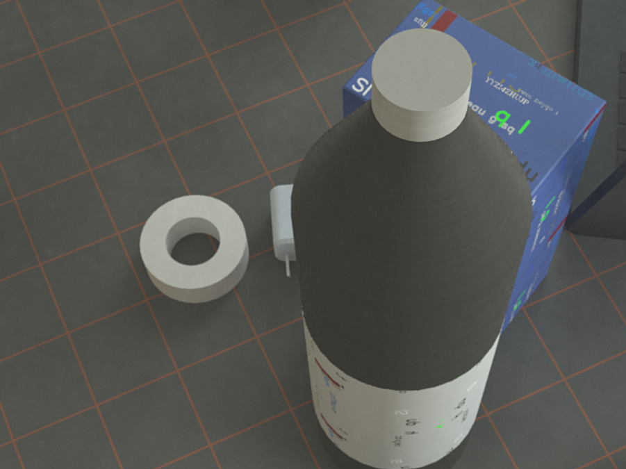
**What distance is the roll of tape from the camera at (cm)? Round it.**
65

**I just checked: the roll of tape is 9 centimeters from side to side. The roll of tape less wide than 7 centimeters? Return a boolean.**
False

